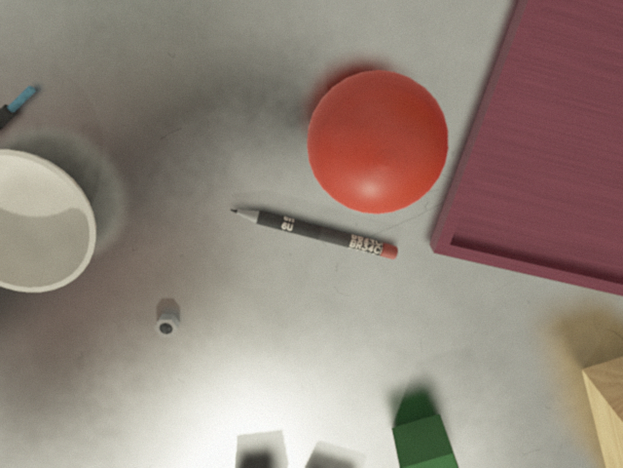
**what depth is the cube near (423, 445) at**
It's about 345 mm away.

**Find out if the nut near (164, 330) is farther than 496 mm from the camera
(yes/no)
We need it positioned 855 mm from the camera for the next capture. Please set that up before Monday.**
no

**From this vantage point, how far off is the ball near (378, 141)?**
Looks like 222 mm.

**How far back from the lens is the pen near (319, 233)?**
About 302 mm from the camera.

